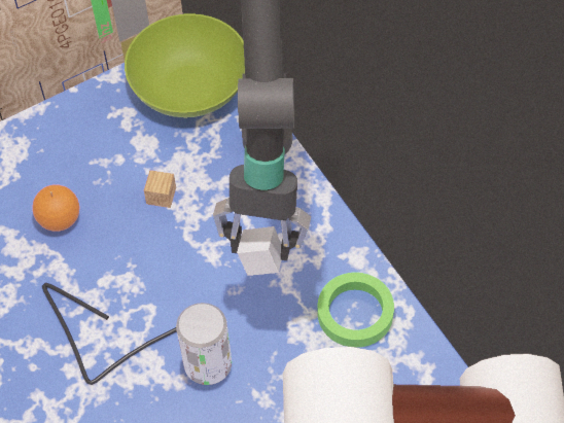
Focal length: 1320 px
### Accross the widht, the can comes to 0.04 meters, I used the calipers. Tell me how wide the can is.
0.04 meters.

